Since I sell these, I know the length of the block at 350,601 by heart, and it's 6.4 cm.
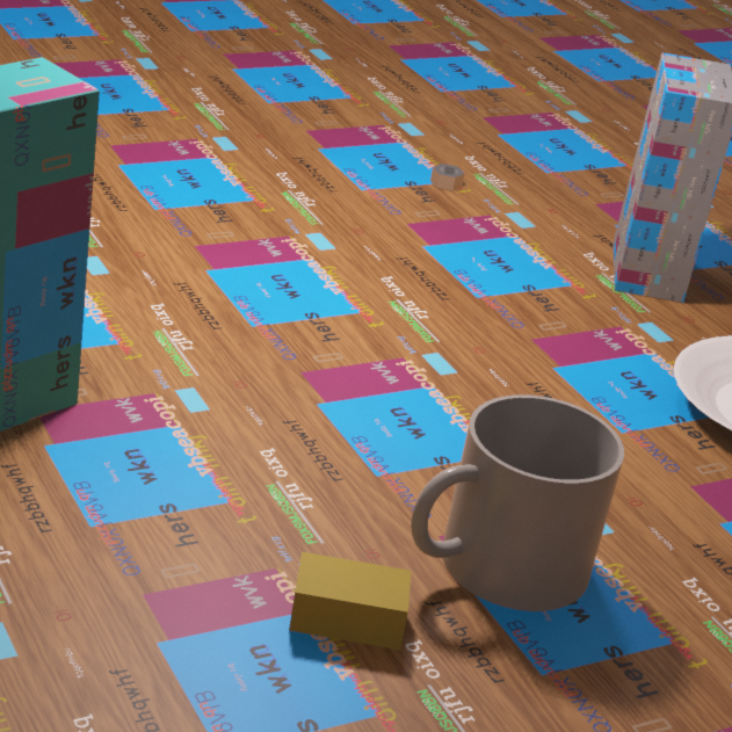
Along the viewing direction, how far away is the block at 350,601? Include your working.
True span ~ 6.4 cm (given)
Opposite edges: (295, 591), (408, 610)
Span in pixels = sqrt((408 - 295)**2 + (610 - 591)**2) = 115 px
Focal length ~ 1620 px
Distance from the camera = focal length * true span / span in pixels = 1620 * 6.4 / 115 = 90.2 cm
